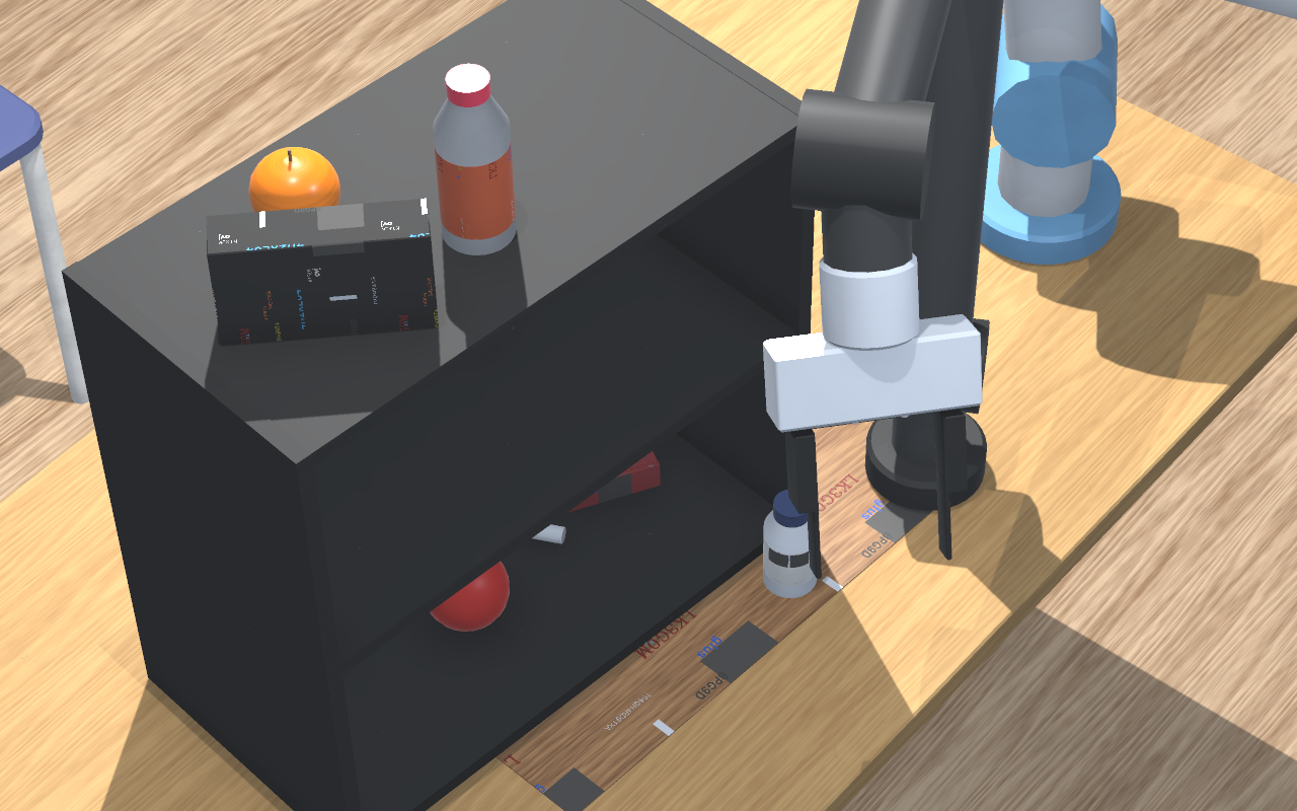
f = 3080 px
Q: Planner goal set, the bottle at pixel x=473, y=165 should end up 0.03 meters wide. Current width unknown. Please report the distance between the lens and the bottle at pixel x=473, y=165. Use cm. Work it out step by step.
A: Actual span ~ 5.1 cm
Opposite edges: (436, 162), (511, 156)
Span in pixels = sqrt((511 - 436)**2 + (162 - 156)**2) = 75 px
Distance from the camera = focal length * actual span / span in pixels = 3080 * 5.1 / 75 = 209.4 cm
